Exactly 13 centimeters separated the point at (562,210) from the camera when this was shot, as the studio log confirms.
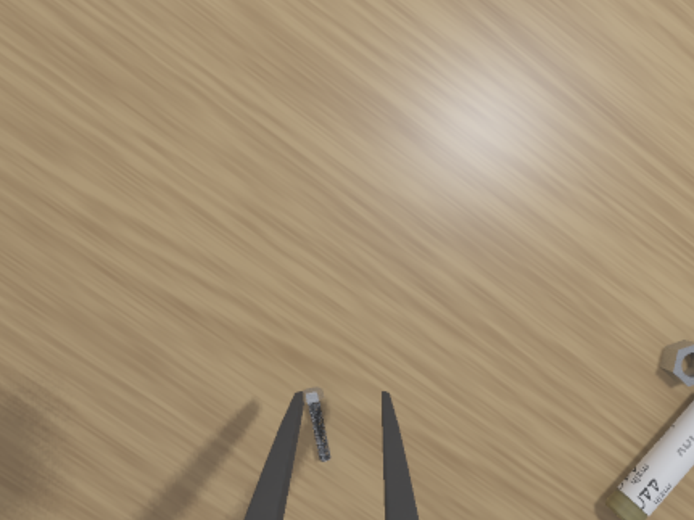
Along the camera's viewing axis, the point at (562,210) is 13 centimeters out.
